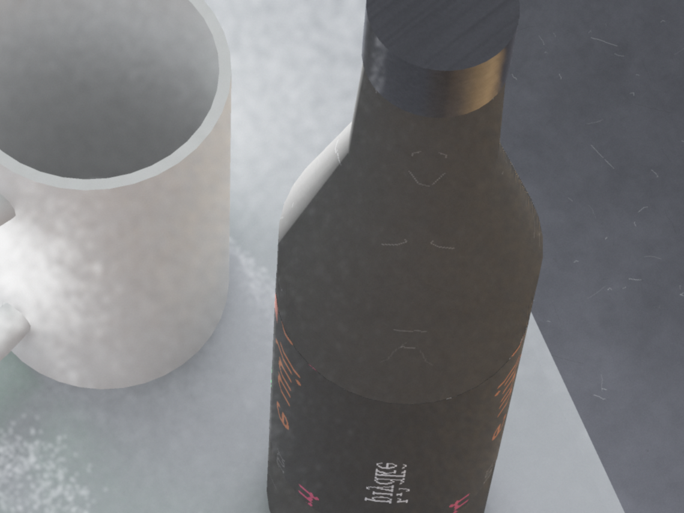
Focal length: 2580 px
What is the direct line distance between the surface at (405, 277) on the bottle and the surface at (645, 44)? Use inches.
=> 65
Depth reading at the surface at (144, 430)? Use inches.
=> 27.9
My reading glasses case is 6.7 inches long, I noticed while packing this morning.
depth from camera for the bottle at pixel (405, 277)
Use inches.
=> 21.8
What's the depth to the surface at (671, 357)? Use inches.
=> 80
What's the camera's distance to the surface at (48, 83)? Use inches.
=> 27.3
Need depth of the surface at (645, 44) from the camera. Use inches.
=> 85.6
